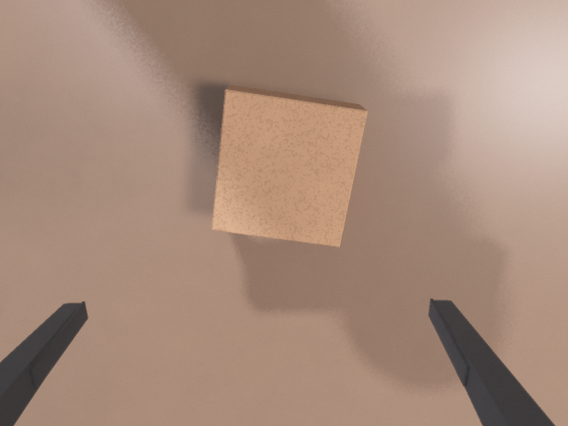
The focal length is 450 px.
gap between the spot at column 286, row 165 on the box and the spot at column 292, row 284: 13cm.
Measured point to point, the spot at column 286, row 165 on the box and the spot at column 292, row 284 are 13cm apart.
